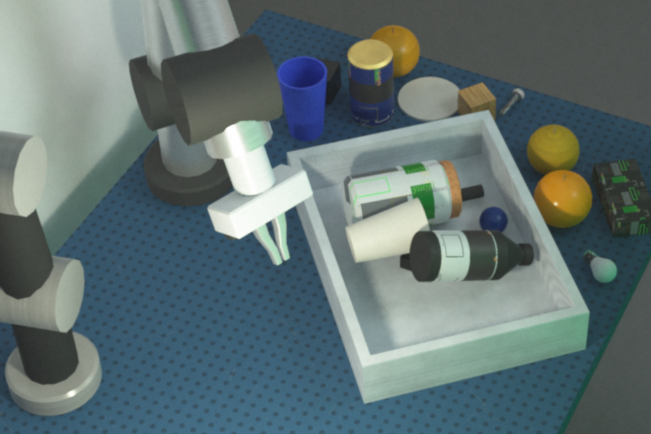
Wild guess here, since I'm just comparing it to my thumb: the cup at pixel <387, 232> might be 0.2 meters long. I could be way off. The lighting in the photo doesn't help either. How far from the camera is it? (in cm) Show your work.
Actual size ≈ 10.7 cm
Edge pixels: (351, 250), (426, 219)
Size in pixels = √((426 − 351)² + (250 − 219)²) = 81 px
Focal length ≈ 1590 px
Distance from the camera = focal length × actual size ÷ size in pixels = 1590 × 10.7 ÷ 81 = 210.0 cm
